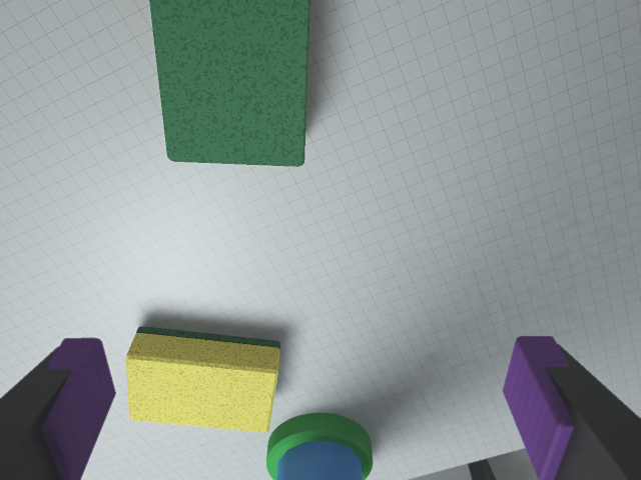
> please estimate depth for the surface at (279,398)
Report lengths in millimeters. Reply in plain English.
Around 428 millimeters.
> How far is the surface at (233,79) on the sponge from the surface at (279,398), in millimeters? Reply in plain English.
It comes to 268 millimeters.
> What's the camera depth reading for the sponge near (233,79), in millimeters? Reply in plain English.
Close to 257 millimeters.
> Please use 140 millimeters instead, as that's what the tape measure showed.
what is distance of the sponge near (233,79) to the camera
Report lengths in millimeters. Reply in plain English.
That's 140 millimeters.
